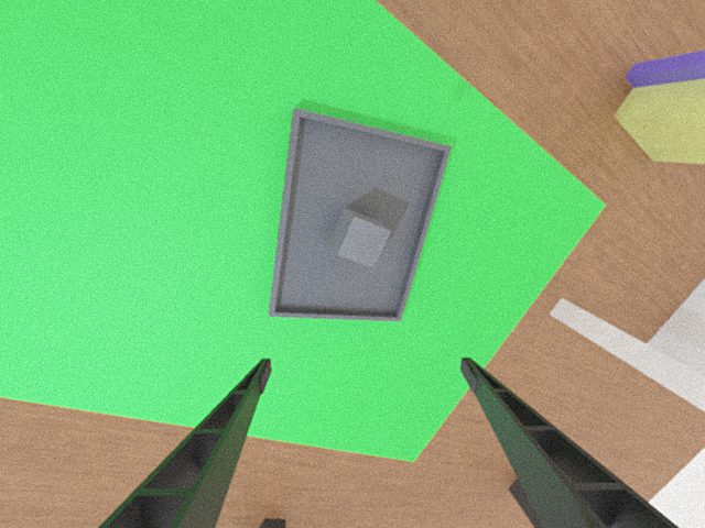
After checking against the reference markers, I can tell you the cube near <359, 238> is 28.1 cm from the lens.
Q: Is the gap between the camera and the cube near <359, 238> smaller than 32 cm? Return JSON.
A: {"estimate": true}
